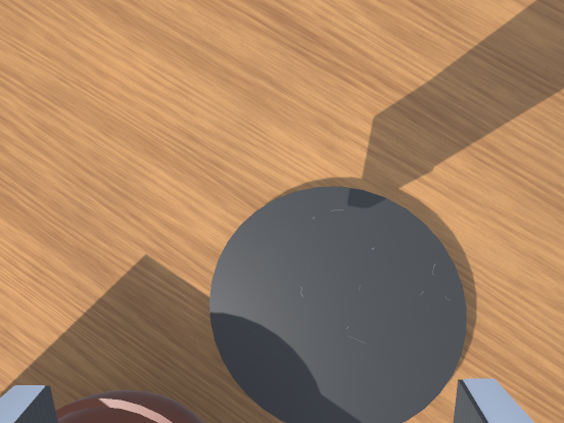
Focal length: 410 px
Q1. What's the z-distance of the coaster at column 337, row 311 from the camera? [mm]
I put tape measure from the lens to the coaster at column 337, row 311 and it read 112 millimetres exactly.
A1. 112

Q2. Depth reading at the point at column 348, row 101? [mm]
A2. 110

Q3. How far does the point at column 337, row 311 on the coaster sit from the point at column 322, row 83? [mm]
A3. 62

